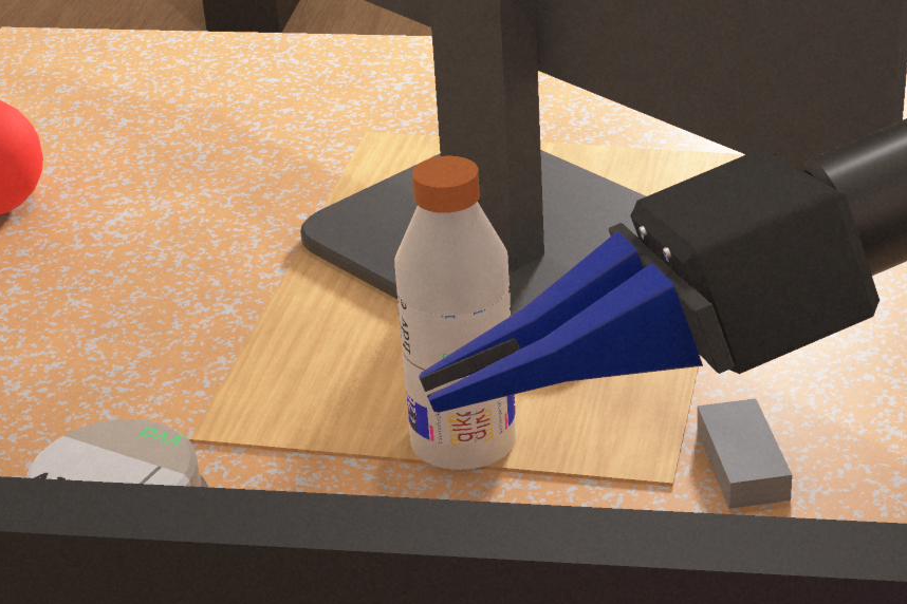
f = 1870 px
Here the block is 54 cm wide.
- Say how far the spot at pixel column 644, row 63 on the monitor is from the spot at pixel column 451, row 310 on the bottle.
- Around 17.3 cm.
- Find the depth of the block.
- Around 88.8 cm.
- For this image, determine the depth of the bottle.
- Around 85.5 cm.
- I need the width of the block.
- It looks closer to 3.4 cm, so I'd double-check that 54 cm.
